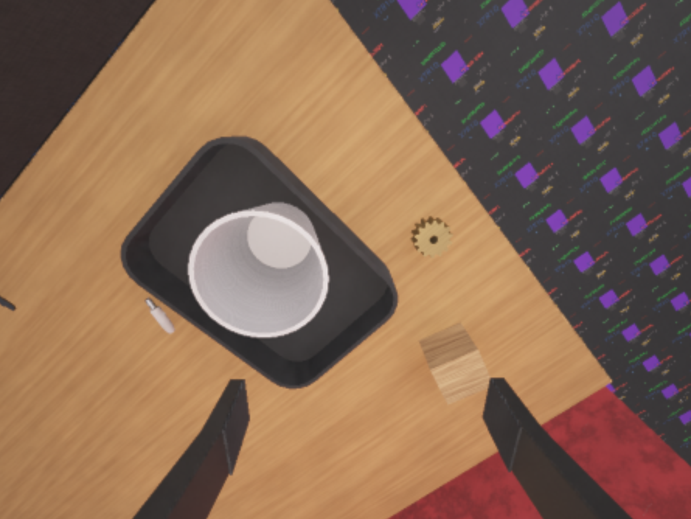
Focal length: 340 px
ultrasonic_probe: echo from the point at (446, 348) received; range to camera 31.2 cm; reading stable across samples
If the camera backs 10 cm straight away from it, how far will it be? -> 41.2 cm
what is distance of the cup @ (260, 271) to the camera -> ~28.8 cm
